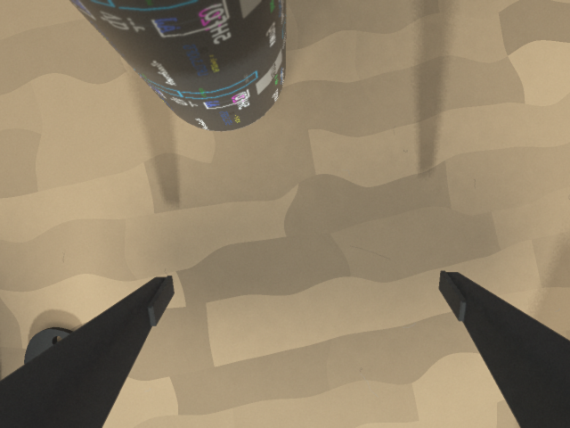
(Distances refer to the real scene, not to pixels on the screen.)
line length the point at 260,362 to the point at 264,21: 12.7 centimeters
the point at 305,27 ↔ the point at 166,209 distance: 9.6 centimeters
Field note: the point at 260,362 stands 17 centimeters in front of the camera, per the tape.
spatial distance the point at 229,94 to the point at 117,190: 7.4 centimeters
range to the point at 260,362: 17 centimeters
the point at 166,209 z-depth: 17.3 centimeters
